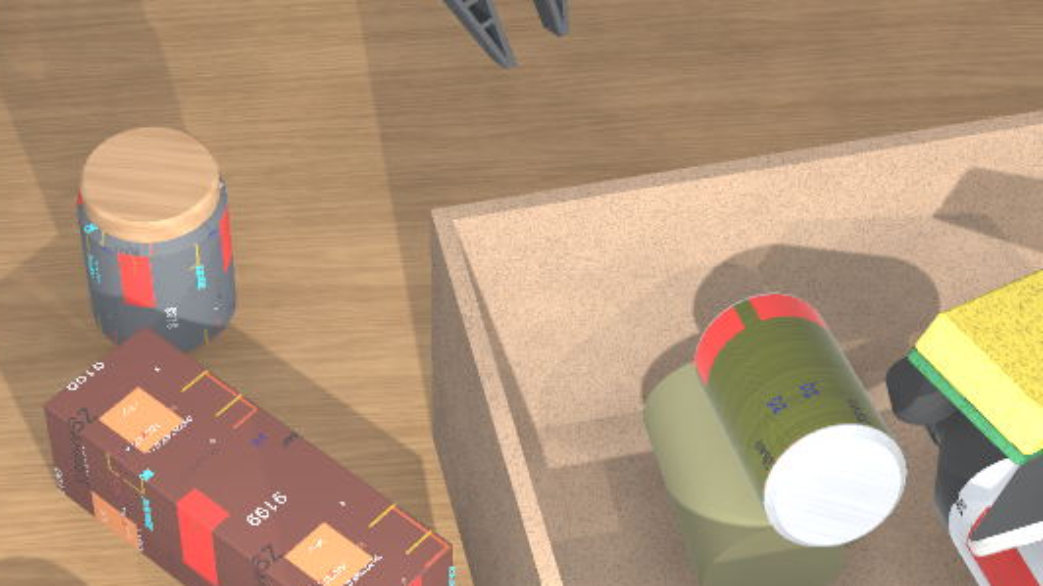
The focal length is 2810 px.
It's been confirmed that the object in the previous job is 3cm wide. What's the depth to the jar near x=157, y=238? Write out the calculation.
True size ≈ 7.6 cm
Edges: (82, 247), (230, 233)
Size in pixels = √((230 - 82)² + (247 - 233)²) = 149 px
Distance from the camera = focal length × true size / size in pixels = 2810 × 7.6 / 149 = 143.3 cm
